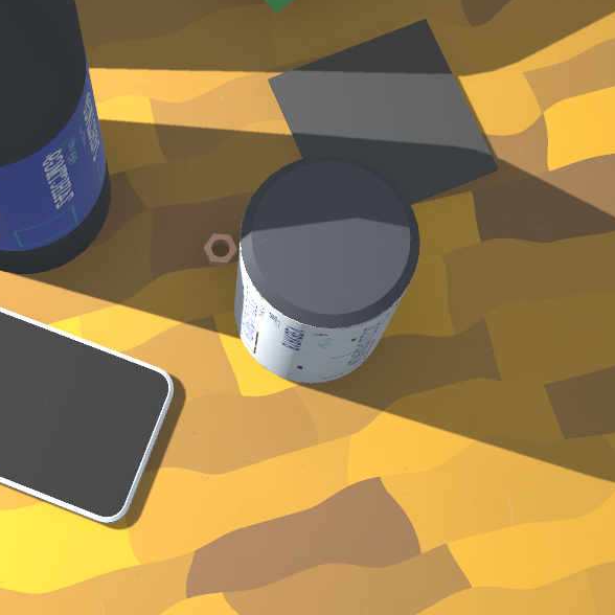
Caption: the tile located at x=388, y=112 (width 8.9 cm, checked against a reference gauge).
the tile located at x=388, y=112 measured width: 8.9 cm.
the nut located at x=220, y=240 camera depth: 76.7 cm.
